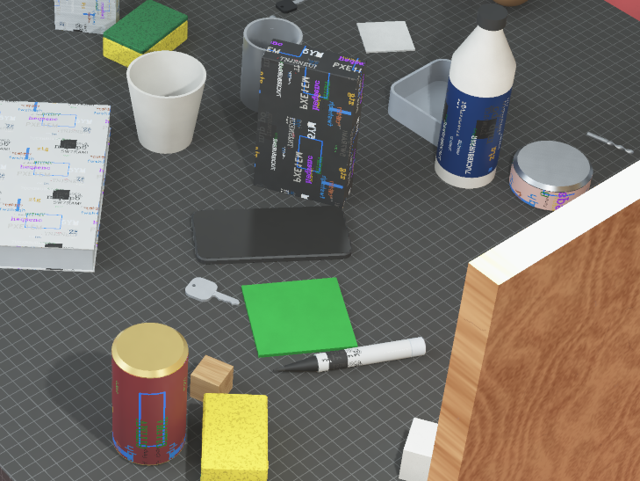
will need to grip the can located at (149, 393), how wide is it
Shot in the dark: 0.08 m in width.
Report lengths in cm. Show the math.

Distance from the camera ≈ 143.4 cm
Edges: (112, 393), (186, 393)
Size in the image = 186 − 112 = 74 px
Focal length ≈ 1650 px
Actual size = distance from the camera × size in the image ÷ focal length = 143.4 × 74 ÷ 1650 = 6.4 cm
